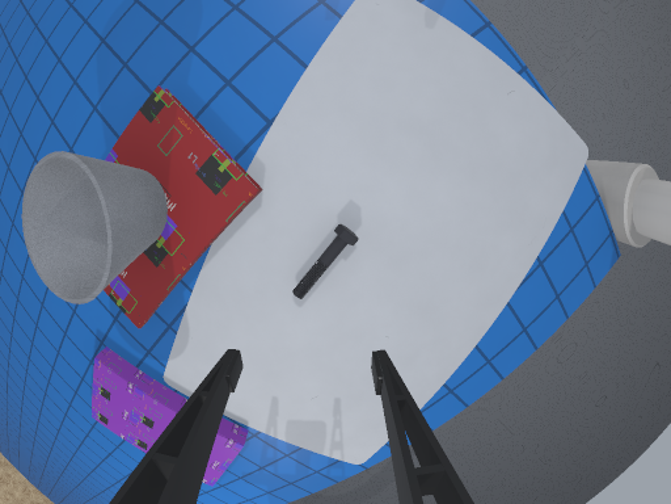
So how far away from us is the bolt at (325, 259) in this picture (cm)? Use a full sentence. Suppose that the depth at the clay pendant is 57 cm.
In camera coordinates, the bolt at (325, 259) has a depth of 21.3 cm.
